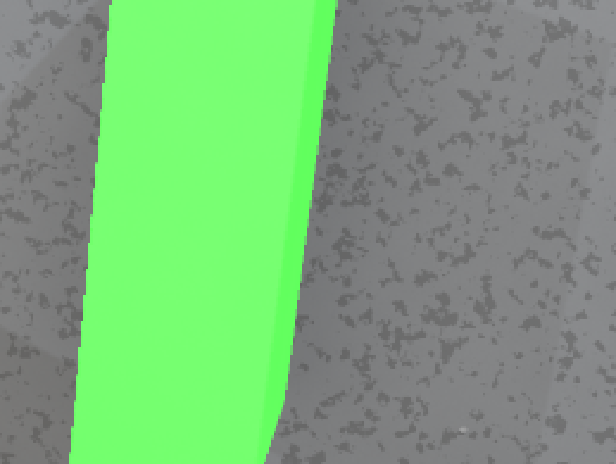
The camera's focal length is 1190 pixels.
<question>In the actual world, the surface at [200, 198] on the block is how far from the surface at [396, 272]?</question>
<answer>The direct distance between the surface at [200, 198] on the block and the surface at [396, 272] works out to 6.9cm.</answer>
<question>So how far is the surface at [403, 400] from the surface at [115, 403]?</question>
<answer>The 3D distance between the surface at [403, 400] and the surface at [115, 403] comes to 7.9cm.</answer>
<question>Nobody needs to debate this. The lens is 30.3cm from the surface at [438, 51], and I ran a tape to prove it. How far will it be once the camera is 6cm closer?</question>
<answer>It works out to 24.3cm.</answer>
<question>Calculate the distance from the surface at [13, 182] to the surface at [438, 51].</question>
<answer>The Euclidean distance from the surface at [13, 182] to the surface at [438, 51] measures 12cm.</answer>
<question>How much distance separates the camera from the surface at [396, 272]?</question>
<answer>Measured from the camera, the surface at [396, 272] is 32.4cm away.</answer>
